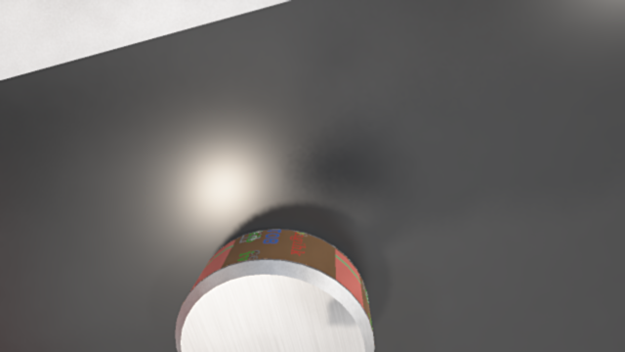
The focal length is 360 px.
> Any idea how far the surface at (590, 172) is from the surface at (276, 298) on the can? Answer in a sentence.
The direct distance between the surface at (276, 298) on the can and the surface at (590, 172) works out to 0.143 m.
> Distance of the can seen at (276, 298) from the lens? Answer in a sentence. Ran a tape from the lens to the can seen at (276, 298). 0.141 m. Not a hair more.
Seen from the camera, the can seen at (276, 298) lies at a depth of 0.141 m.
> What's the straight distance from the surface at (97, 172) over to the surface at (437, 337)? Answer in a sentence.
As the crow flies, the surface at (97, 172) to the surface at (437, 337) is 0.185 m.
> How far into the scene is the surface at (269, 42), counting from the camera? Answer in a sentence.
The range from the camera to the surface at (269, 42) is 0.145 m.
